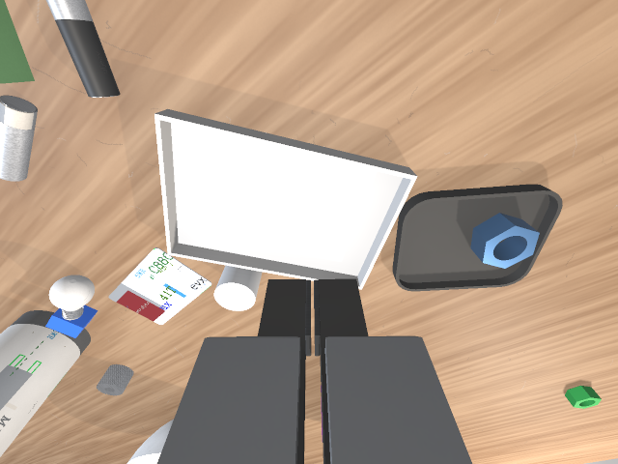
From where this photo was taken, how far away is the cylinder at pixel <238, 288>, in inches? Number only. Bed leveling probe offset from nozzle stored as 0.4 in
7.3

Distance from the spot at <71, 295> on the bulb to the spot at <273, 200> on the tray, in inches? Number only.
7

